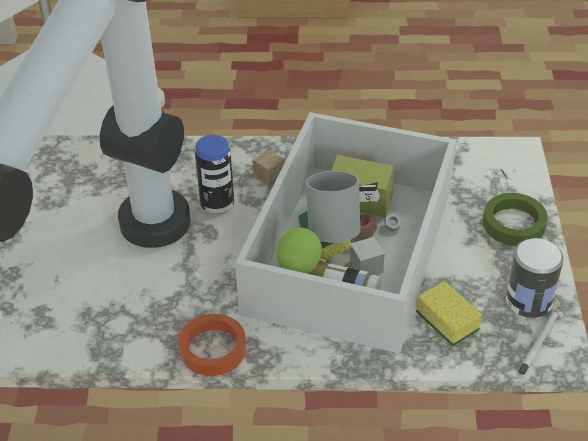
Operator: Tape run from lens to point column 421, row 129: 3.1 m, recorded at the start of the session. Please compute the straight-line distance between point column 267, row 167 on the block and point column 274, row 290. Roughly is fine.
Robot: 0.3 m
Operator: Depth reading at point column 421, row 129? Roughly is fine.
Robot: 3.1 m
